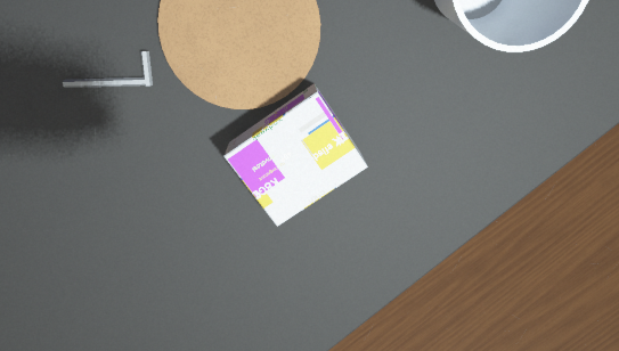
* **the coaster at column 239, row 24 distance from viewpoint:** 36.6 centimetres
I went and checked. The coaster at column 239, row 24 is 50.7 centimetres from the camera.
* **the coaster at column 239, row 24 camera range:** 50.7 centimetres
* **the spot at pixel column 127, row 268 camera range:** 57.4 centimetres
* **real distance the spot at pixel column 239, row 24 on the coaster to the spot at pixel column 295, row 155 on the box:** 12.5 centimetres
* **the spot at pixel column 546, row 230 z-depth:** 159.7 centimetres
